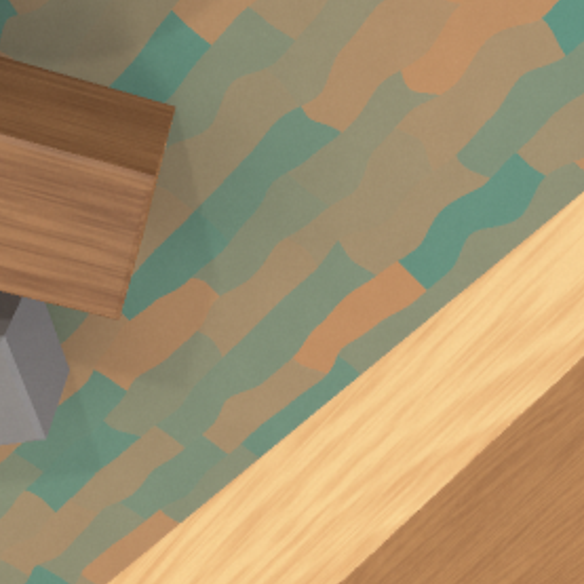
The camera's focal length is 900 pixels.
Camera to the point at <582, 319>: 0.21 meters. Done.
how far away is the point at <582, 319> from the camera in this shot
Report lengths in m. 0.21 meters
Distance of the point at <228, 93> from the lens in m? Approximately 0.179 meters
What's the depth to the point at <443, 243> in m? Approximately 0.197 meters
